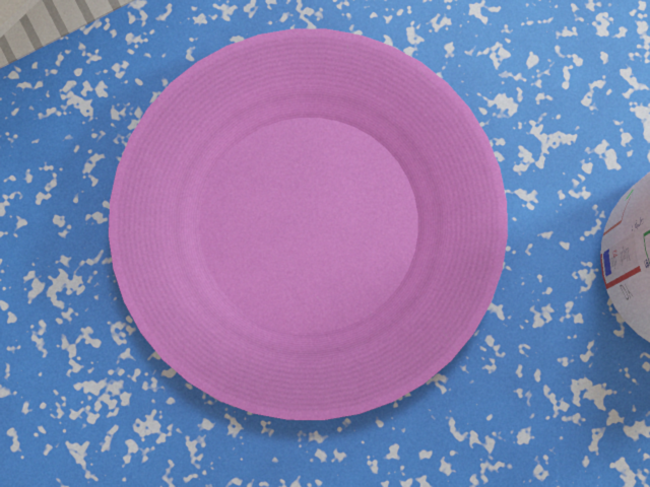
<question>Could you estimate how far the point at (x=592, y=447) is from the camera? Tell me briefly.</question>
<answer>I'd estimate 17.4 in.</answer>
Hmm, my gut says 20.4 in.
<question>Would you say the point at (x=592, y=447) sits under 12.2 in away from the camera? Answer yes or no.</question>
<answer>No.</answer>
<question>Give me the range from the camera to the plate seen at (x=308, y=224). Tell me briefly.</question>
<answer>Maybe 17.9 in.</answer>
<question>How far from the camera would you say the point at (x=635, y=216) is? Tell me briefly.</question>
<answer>The camera is 15.7 in from the point at (x=635, y=216).</answer>
